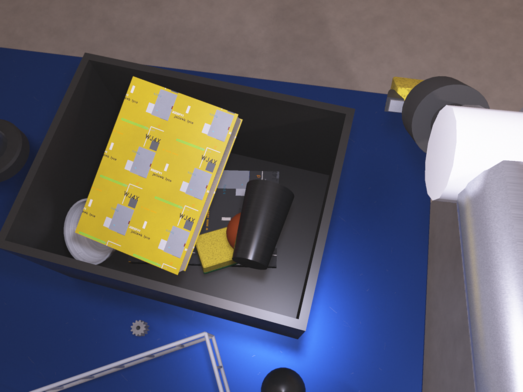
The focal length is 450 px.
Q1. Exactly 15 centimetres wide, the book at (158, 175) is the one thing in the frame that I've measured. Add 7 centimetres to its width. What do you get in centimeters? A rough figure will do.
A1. That would be 22 centimetres.

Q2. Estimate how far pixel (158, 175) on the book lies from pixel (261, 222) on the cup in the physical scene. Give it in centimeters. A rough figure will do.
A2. 14 centimetres

